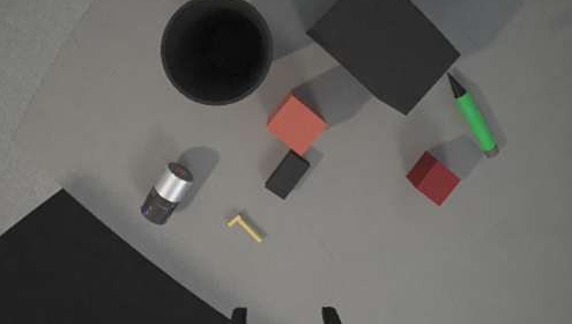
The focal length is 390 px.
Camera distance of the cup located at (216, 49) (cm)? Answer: That's 36.3 centimeters.
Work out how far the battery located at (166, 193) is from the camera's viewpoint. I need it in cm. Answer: 37.6 centimeters or so.
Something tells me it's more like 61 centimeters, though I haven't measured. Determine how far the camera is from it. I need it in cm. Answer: About 37.6 centimeters.
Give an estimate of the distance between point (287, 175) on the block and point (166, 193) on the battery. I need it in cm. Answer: 12.3 centimeters or so.
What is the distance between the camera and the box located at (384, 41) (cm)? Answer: Approximately 27.3 centimeters.
